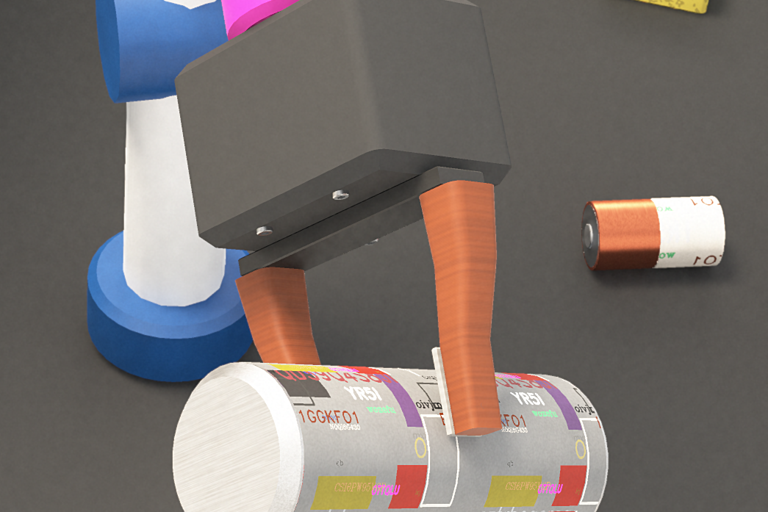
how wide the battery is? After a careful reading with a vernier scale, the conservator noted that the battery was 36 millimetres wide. Using the given value, 36 millimetres.
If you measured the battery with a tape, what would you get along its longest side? 74 millimetres end to end.
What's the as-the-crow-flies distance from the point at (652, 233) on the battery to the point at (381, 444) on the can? Straight line: 535 millimetres.
